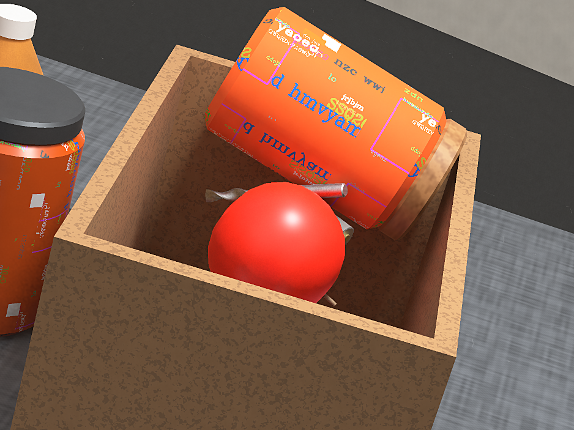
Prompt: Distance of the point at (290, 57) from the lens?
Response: 1023 millimeters

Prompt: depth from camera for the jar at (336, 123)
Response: 1022 millimeters

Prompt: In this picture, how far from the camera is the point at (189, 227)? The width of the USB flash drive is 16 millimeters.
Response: 1156 millimeters

